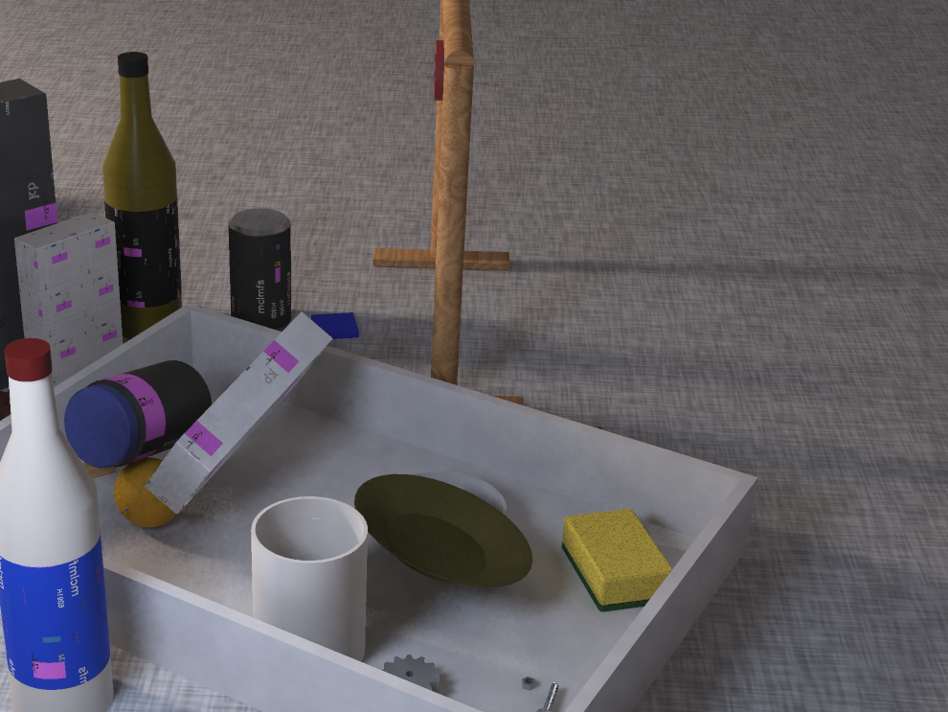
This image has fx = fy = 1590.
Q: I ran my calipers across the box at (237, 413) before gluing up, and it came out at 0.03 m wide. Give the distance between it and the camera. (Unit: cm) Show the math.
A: Actual size: about 3.0 cm (as stated)
Edges: (220, 396), (255, 427)
Apparent size = sqrt((255 - 220)^2 + (427 - 396)^2) = 47 px
Depth = focal length * actual size / apparent size = 1590 * 3.0 / 47 = 101.5 cm
